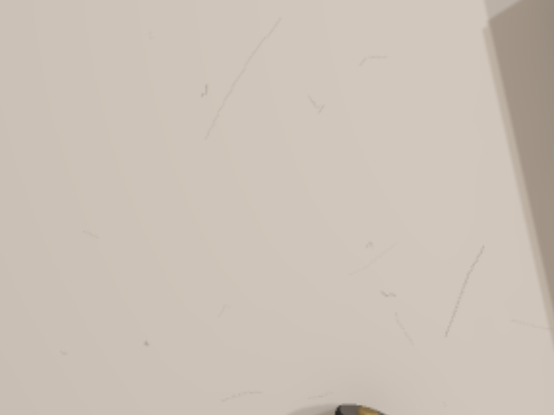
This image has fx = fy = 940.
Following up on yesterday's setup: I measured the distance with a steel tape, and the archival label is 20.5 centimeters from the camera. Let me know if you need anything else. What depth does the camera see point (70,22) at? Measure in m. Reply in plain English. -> 0.214 meters or so.
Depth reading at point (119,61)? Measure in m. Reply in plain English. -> Estimated at 0.214 meters.
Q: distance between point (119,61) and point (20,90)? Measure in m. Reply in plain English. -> The distance is about 0.023 meters.
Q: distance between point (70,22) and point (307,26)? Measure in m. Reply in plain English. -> It's about 0.051 meters.
